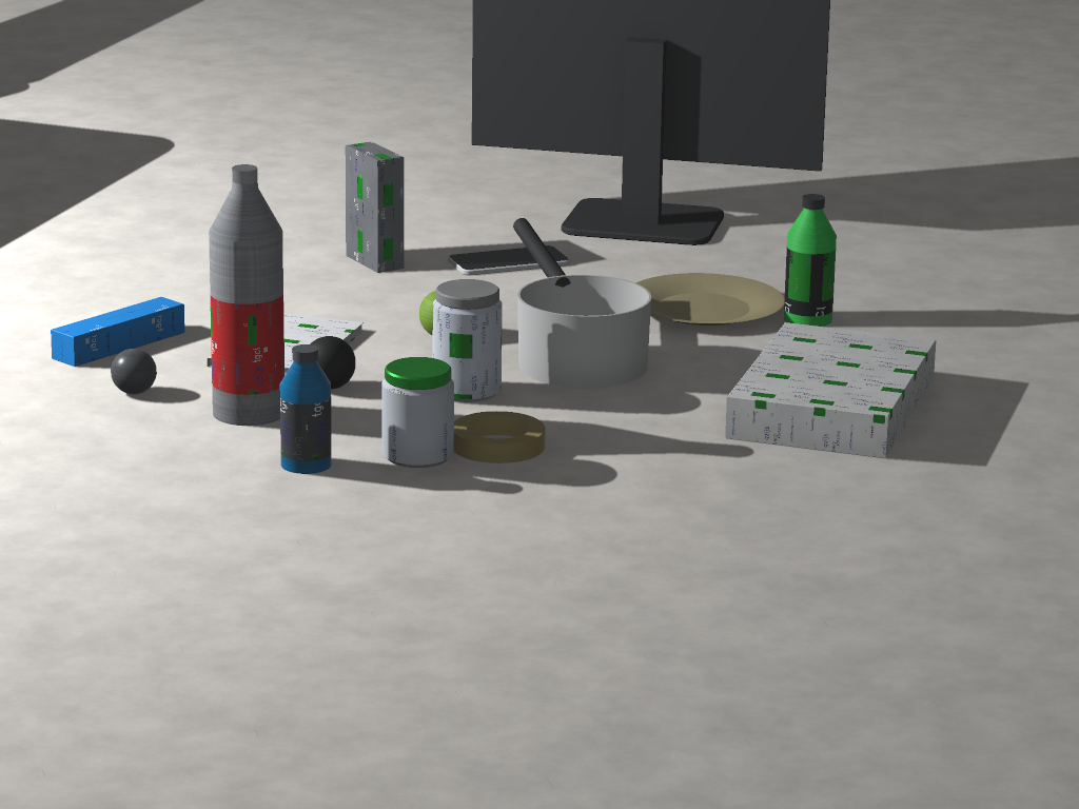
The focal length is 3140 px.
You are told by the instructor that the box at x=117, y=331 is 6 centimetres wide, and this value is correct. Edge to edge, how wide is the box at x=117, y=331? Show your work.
True span = 6.0 cm (from the question)
There's nothing to calculate: the width is 6.0 cm.
